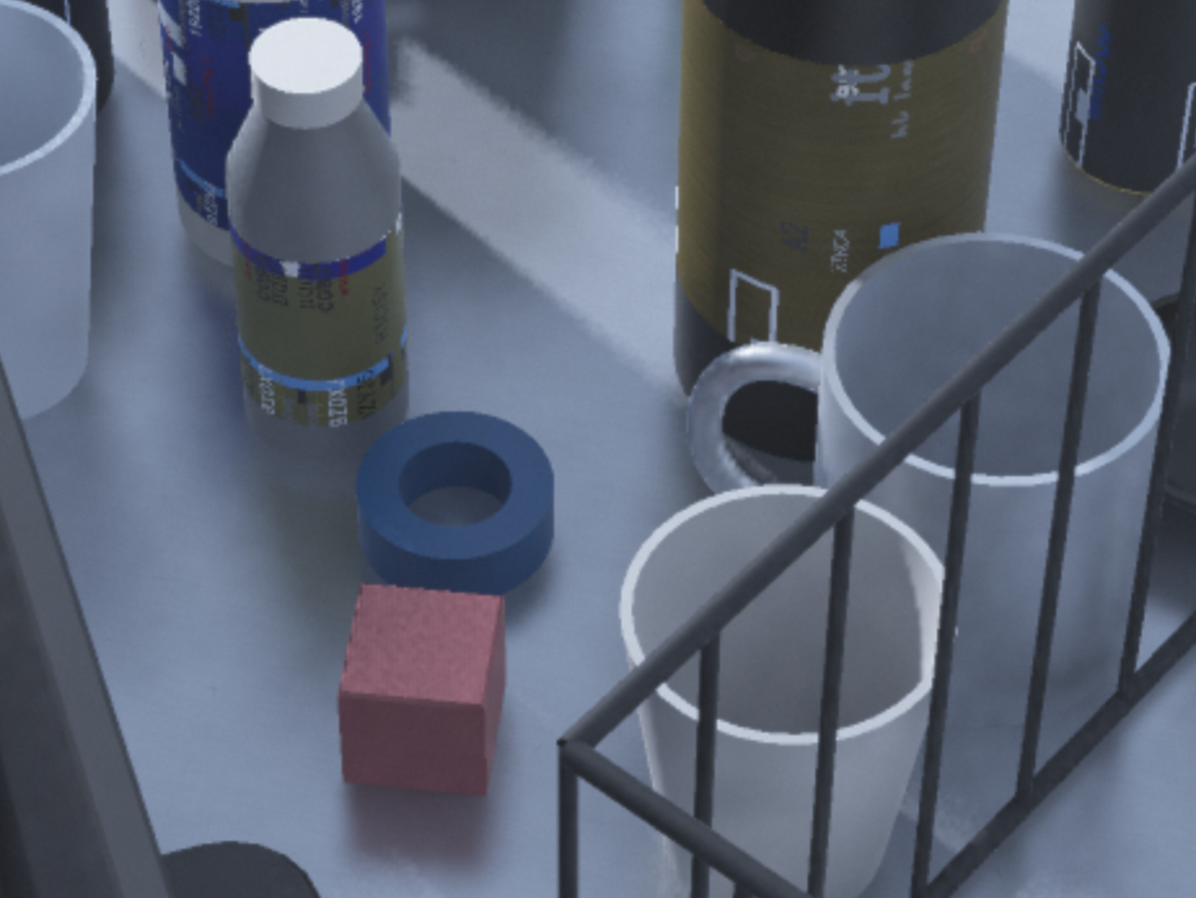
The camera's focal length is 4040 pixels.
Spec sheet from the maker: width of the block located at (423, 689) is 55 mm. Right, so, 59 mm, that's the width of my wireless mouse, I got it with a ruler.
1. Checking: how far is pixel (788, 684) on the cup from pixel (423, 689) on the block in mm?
118 mm.
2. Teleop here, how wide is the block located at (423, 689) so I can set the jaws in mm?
55 mm.
